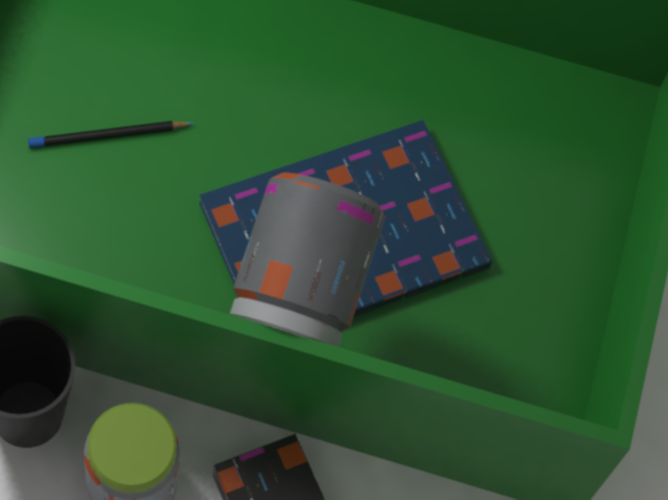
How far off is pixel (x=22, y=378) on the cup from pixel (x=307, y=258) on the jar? around 0.9 feet
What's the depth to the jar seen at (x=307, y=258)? around 4.3 feet
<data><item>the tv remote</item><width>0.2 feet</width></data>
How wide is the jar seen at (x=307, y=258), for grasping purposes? around 0.3 feet
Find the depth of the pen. around 5.1 feet
